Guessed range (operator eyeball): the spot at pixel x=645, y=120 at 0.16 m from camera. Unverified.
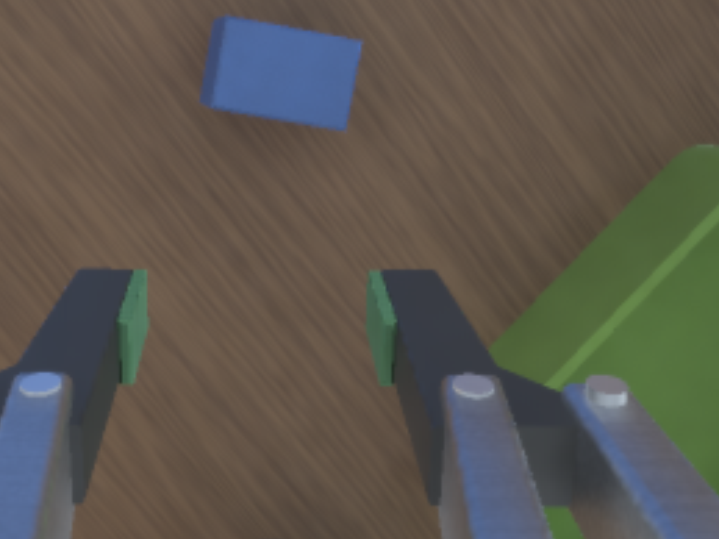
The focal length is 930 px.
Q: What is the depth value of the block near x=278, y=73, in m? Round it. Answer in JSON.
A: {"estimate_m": 0.34}
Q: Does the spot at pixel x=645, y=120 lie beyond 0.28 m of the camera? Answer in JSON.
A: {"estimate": true}
